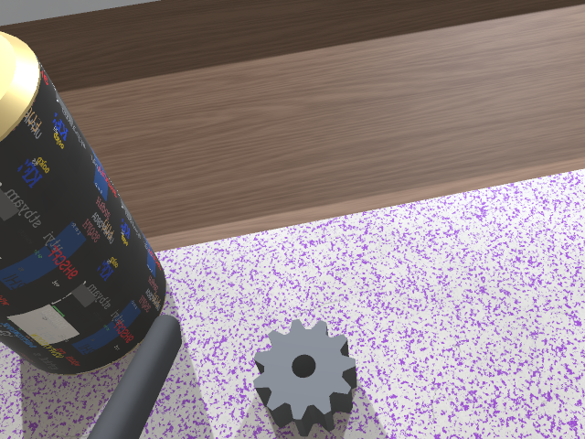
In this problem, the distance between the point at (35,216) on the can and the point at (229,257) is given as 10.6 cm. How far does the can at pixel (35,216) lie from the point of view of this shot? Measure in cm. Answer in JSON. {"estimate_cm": 15.8}
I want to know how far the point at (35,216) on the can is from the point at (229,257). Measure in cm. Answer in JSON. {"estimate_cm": 10.6}
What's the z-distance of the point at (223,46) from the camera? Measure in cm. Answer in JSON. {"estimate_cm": 35.1}
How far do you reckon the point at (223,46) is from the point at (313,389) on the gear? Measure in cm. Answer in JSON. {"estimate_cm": 24.1}
